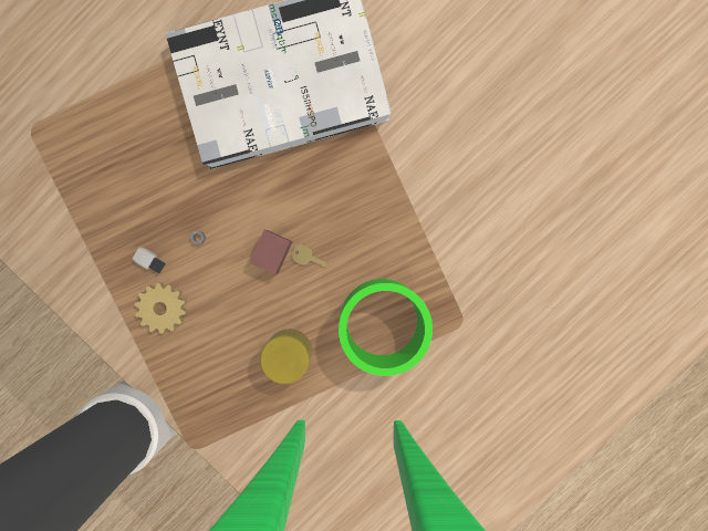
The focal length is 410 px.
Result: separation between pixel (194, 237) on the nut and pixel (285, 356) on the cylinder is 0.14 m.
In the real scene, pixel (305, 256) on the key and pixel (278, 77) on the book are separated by 0.16 m, point to point.
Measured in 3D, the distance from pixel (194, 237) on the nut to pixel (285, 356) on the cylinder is 0.14 m.
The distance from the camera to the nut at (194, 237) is 0.38 m.
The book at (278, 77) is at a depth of 0.36 m.
